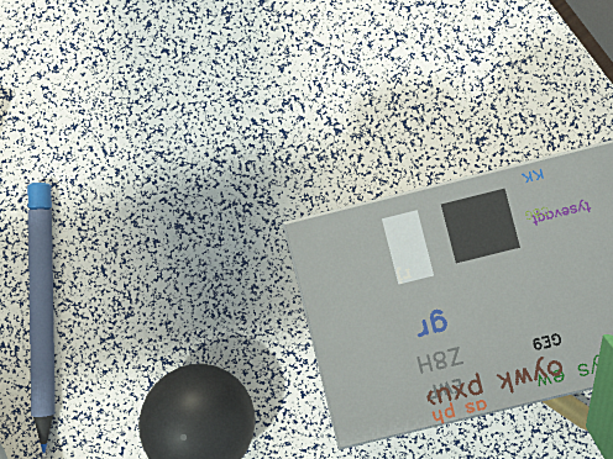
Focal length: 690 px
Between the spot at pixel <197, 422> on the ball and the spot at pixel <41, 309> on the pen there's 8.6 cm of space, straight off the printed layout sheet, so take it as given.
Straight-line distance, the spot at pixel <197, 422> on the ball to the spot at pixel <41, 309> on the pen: 8.6 cm.
